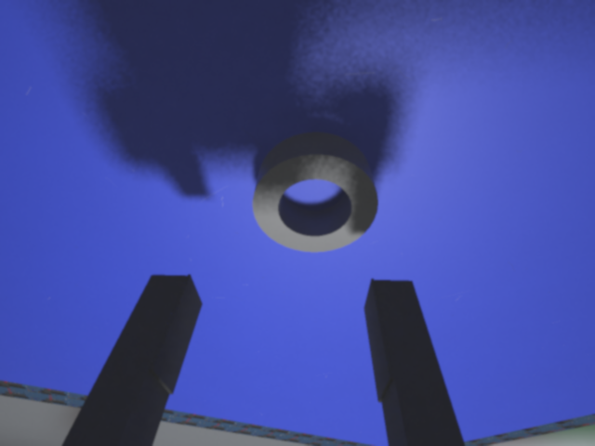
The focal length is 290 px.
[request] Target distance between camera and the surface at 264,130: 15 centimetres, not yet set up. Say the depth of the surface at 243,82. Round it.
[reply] 11 centimetres
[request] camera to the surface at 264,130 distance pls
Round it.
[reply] 12 centimetres
